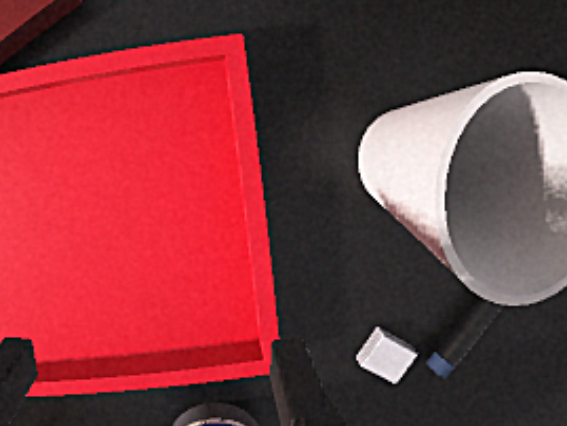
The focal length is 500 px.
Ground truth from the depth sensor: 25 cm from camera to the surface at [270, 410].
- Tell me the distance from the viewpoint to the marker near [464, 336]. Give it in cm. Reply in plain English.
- It's 24.5 cm away.
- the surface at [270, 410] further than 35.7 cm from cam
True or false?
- False
